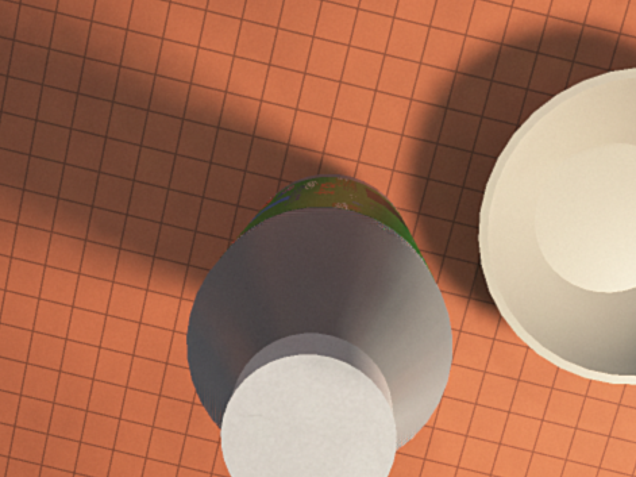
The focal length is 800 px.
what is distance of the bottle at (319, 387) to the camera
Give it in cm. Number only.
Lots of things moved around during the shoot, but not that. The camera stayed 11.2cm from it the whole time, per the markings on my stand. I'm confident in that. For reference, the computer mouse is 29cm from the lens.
11.2
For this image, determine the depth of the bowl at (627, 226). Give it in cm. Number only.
24.7
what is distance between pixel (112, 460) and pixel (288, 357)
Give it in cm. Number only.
17.9
